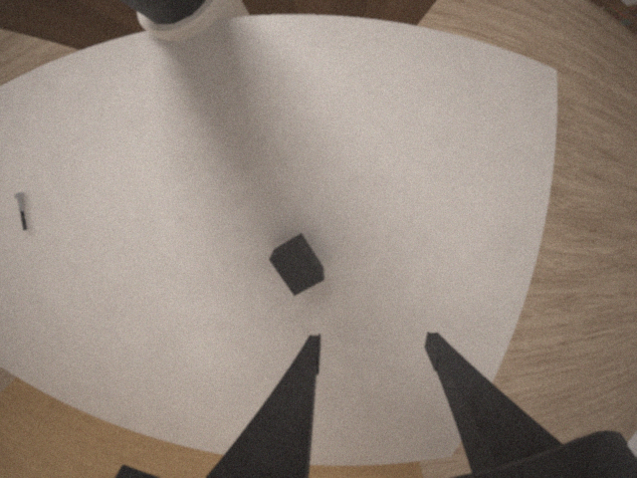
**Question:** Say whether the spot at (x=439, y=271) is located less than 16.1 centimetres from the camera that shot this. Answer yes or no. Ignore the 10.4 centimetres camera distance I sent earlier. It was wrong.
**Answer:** no

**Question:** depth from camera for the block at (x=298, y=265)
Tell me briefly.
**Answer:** The camera sees the block at (x=298, y=265) at a depth of 23.9 centimetres.

